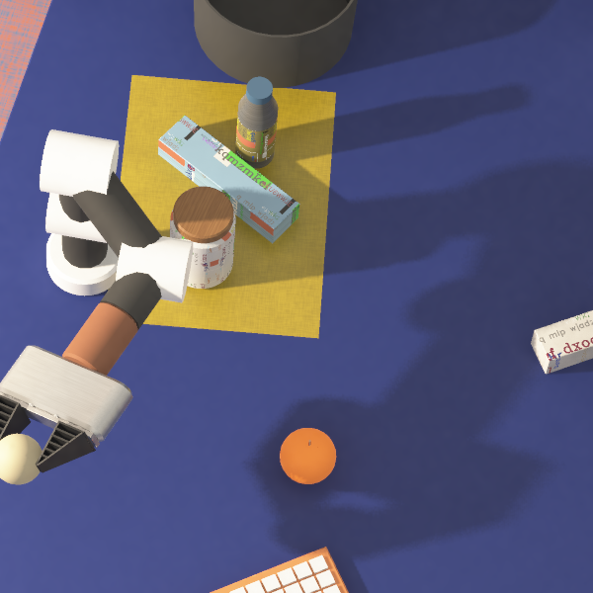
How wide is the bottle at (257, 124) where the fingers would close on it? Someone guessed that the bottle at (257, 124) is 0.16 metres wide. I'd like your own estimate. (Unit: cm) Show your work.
Distance from the camera ≈ 339.9 cm
Edge pixels: (237, 121), (276, 124)
Span in the image = √((276 - 237)² + (124 - 121)²) = 39 px
Focal length ≈ 2940 px
Real span = distance from the camera × span in the image / focal length = 339.9 × 39 / 2940 = 4.5 cm
